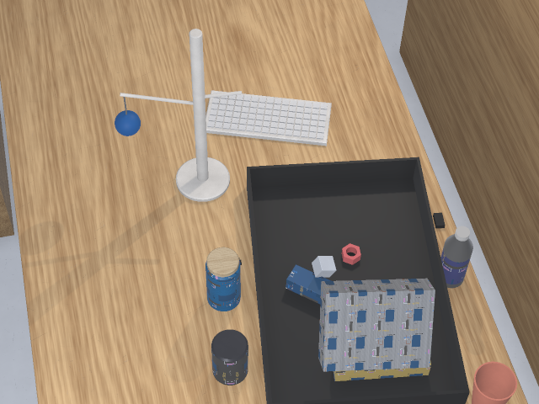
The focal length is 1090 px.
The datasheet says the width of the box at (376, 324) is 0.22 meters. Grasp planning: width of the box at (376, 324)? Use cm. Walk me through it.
Physical size = 22.0 cm, as given
Answer: 22.0 cm
